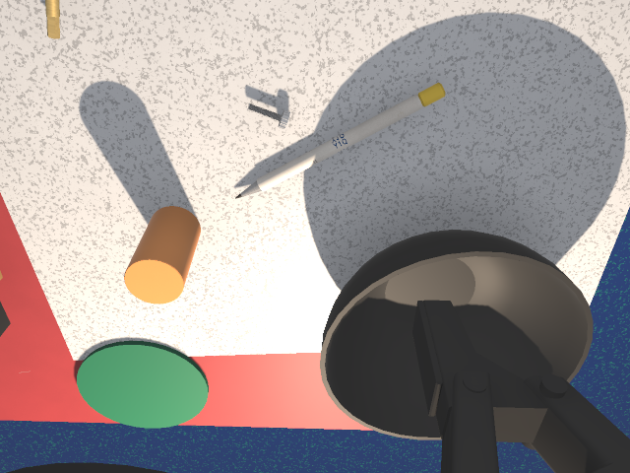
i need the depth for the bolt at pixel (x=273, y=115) 25.5 centimeters.
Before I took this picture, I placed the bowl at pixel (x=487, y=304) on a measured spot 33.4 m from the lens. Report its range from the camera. 33.4 m can't be right. It looks like about 33.4 centimeters.
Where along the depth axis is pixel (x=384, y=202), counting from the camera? 29.4 centimeters.
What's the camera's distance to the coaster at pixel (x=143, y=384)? 37.6 centimeters.
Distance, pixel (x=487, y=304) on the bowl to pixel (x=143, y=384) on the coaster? 26.7 centimeters.
